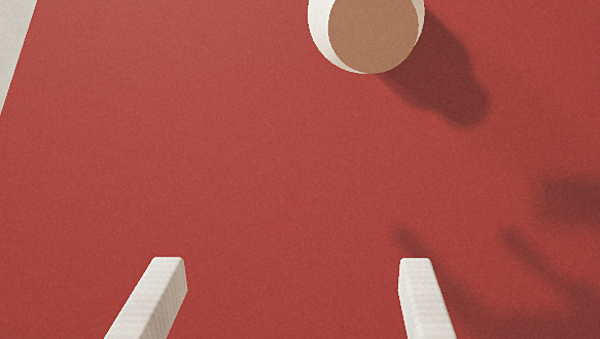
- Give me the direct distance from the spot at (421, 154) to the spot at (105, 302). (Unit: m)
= 0.277
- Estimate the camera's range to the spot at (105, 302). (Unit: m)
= 0.381
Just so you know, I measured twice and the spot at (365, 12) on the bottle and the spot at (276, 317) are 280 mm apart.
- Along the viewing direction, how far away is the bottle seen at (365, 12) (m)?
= 0.135
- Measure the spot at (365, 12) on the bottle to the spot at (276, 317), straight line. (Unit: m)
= 0.28
